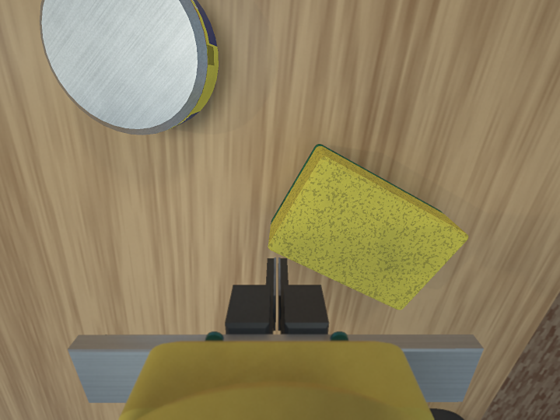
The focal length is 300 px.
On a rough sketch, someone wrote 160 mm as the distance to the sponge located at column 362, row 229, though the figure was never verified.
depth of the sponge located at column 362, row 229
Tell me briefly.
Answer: 182 mm, roughly.
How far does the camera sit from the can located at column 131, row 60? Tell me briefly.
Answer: Roughly 150 mm from the viewpoint.
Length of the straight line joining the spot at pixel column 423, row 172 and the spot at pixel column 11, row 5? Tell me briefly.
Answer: Estimated: 274 mm.
